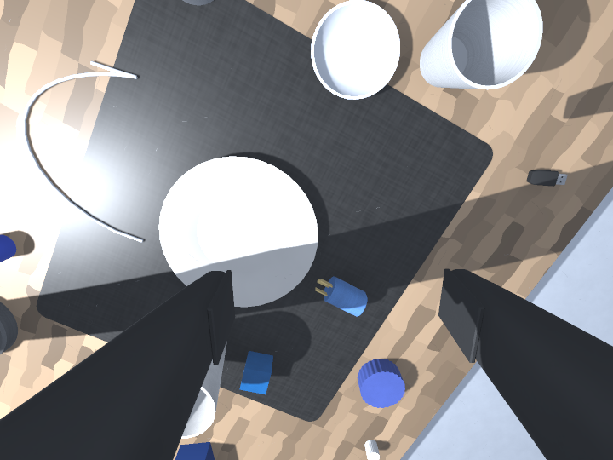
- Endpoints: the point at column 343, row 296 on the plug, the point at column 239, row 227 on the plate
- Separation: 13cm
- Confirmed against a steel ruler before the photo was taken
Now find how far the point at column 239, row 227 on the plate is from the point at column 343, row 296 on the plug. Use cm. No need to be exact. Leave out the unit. 13
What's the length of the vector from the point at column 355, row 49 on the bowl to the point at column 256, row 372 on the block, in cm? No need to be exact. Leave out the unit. 35
